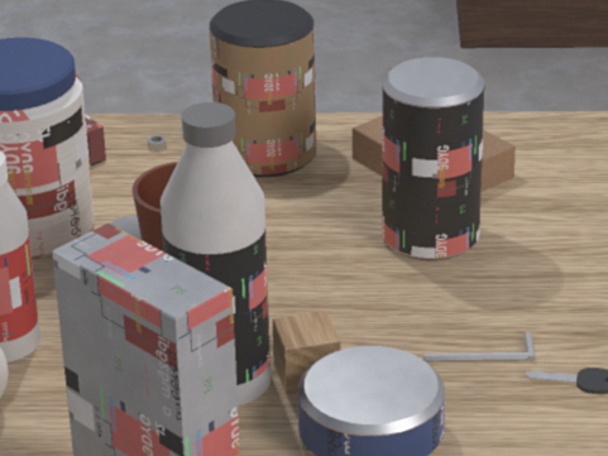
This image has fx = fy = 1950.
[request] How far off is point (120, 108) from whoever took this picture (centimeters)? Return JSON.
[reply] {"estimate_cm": 351.3}
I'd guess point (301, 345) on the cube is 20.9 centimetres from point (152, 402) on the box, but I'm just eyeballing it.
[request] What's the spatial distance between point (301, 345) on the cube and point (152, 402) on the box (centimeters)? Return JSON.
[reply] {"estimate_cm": 19.4}
